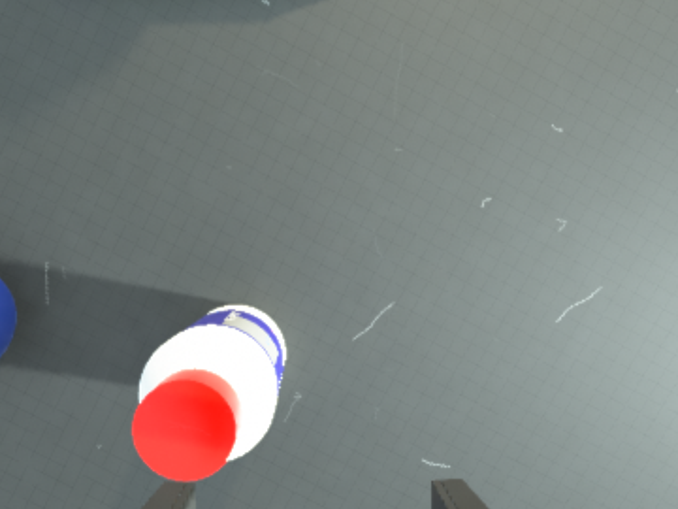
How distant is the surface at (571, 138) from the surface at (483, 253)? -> 67 millimetres.
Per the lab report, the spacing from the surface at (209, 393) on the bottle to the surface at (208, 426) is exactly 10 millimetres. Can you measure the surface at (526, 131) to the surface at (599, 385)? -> 128 millimetres.
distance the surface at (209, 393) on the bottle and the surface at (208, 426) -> 10 millimetres.
